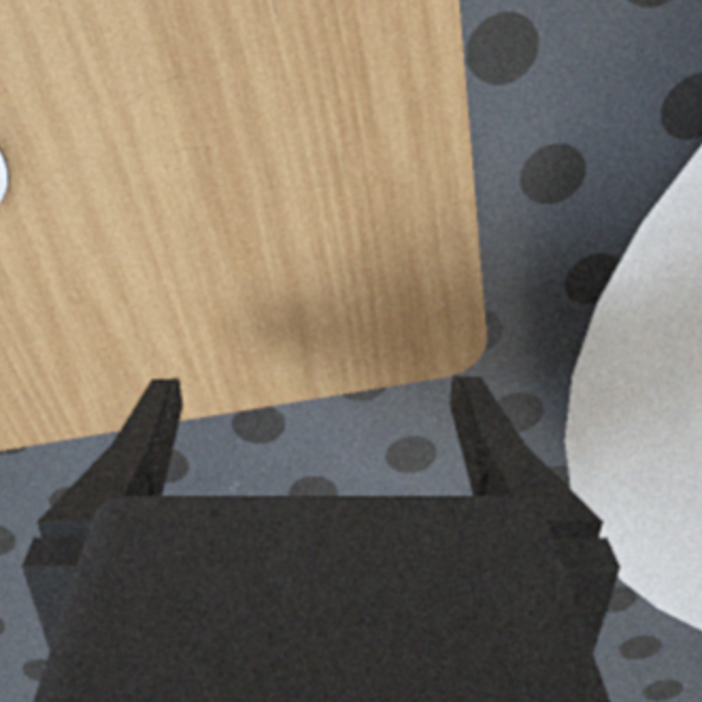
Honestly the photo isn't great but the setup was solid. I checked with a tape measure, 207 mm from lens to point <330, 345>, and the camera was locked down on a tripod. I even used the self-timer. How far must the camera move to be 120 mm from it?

Going by the figure you gave, it's 87 mm.

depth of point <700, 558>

Depth: 249 mm.

